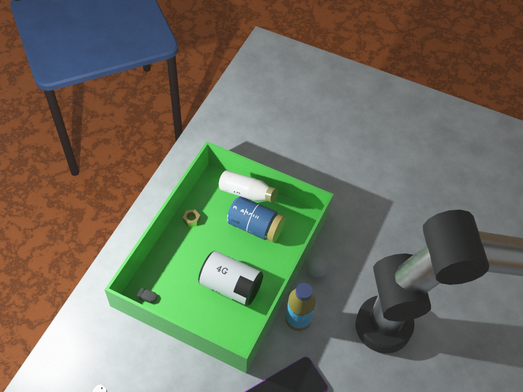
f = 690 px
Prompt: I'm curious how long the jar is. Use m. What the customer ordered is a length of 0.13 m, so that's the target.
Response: The span of the jar along its longest direction is 0.12 m.

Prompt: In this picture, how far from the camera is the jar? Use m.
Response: Measured from the camera, the jar is 1.41 m away.

